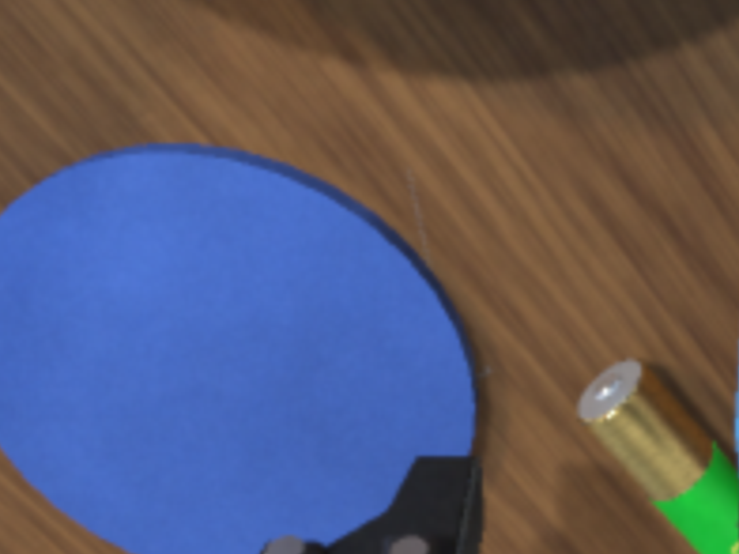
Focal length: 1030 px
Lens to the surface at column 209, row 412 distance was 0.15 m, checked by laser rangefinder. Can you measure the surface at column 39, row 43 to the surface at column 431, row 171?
0.048 m
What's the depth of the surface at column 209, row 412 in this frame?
0.15 m
